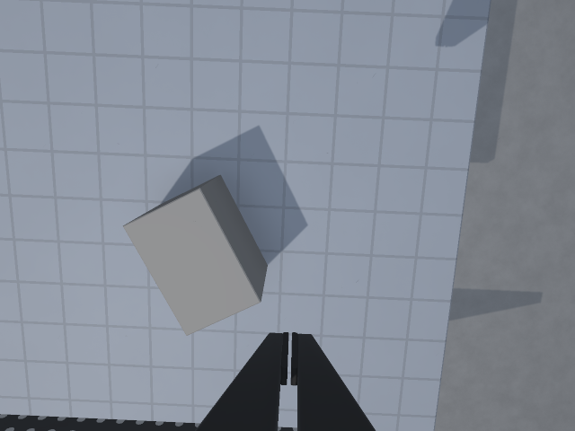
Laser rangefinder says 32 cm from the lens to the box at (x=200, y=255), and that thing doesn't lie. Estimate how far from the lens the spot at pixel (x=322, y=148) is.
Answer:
39.3 cm
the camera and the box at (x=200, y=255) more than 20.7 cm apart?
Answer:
yes
